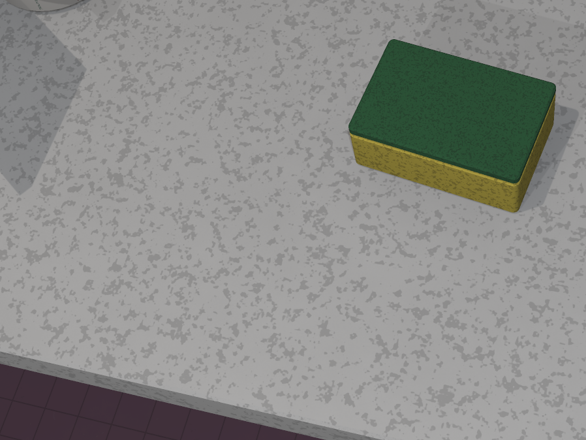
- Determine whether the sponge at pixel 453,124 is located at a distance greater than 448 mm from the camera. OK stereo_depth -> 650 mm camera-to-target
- yes
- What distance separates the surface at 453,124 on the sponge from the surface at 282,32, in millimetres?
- around 148 mm
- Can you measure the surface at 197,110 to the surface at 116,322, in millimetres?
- around 141 mm
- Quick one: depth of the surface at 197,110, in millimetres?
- around 729 mm
